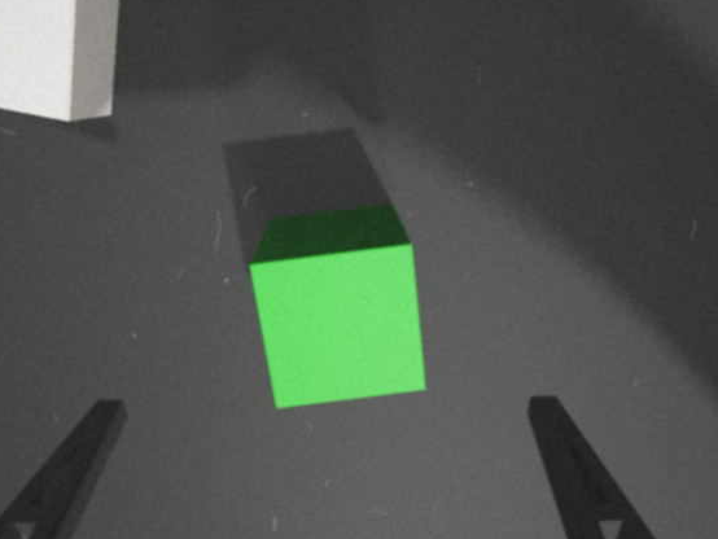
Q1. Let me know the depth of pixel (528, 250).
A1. 0.23 m

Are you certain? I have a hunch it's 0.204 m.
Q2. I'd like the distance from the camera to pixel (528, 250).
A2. 0.23 m

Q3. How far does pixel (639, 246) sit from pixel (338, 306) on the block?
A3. 0.133 m

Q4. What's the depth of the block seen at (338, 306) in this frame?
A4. 0.171 m

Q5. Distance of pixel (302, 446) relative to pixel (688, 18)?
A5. 0.222 m

